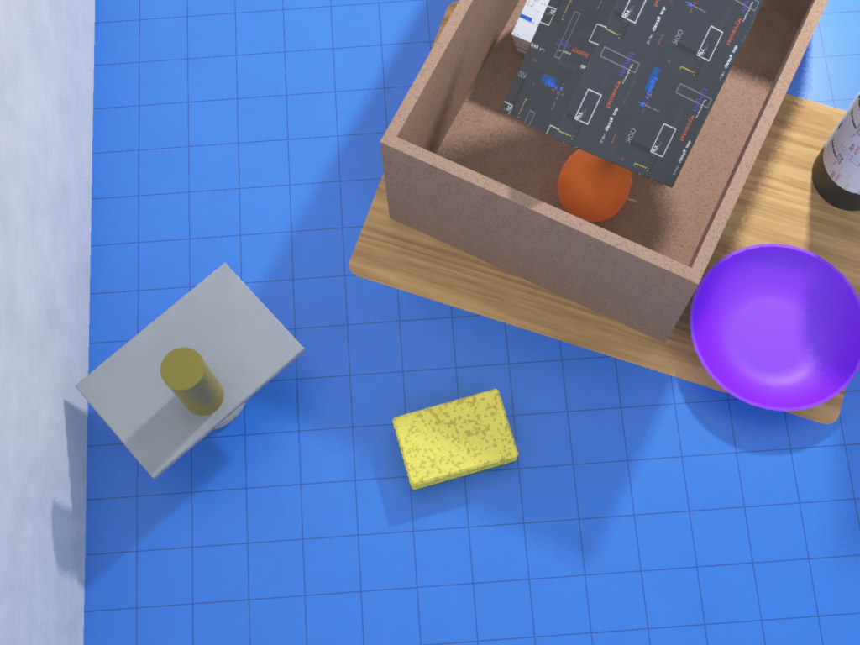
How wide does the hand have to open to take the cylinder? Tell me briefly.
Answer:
Around 3.5 centimeters, I'd say.
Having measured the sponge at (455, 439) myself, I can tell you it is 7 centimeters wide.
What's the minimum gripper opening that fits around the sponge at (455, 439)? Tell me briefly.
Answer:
7 centimeters
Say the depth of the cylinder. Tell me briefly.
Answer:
Depth: 100 centimeters.
